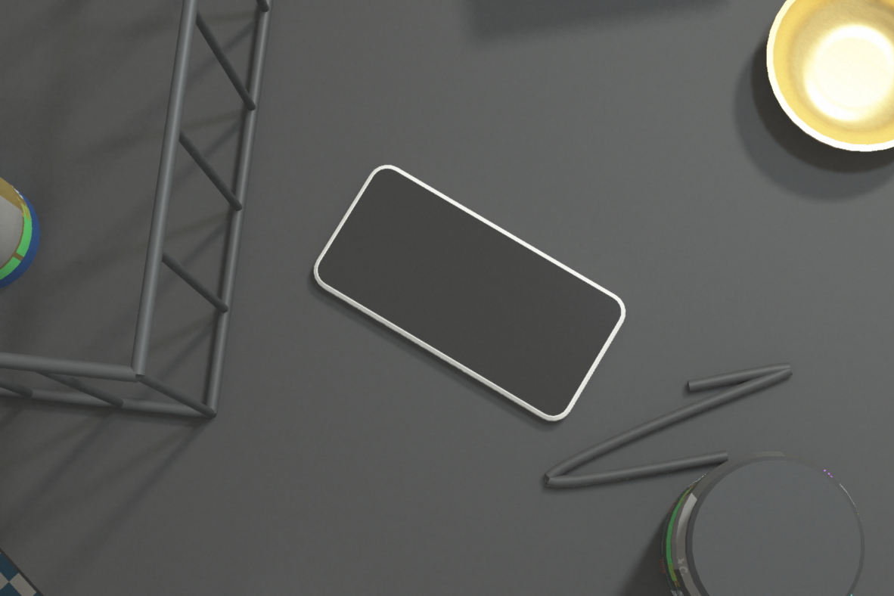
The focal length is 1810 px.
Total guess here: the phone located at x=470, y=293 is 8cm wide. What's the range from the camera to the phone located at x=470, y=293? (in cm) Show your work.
Real size ≈ 7.1 cm
Edges: (433, 352), (505, 231)
Size in pixels = sqrt((505 - 433)^2 + (352 - 231)^2) = 141 px
Depth = focal length * real size / size in pixels = 1810 * 7.1 / 141 = 91.1 cm
